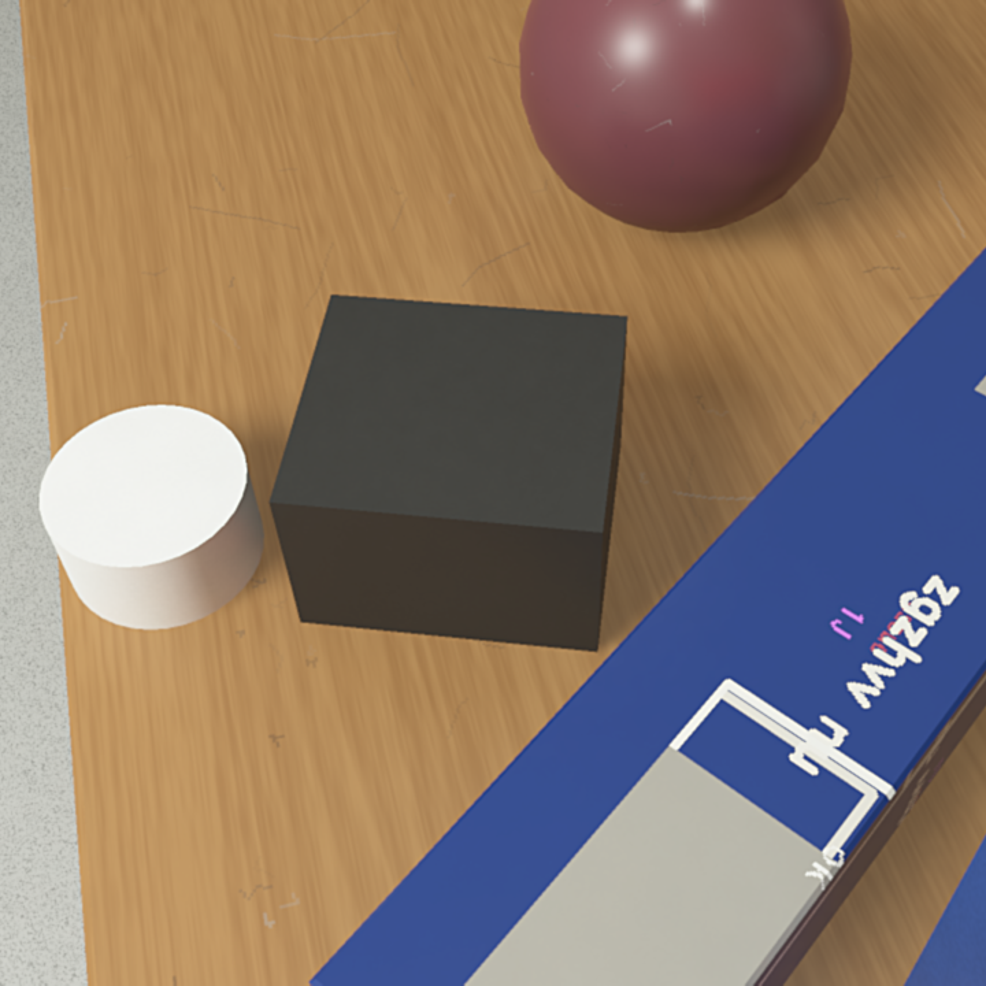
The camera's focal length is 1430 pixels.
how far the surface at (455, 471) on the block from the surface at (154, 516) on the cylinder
In the real scene, the surface at (455, 471) on the block and the surface at (154, 516) on the cylinder are separated by 2.4 in, point to point.
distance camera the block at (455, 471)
The distance between the lens and the block at (455, 471) is 9.8 in.
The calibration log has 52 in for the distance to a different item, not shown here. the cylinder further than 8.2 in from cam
Yes
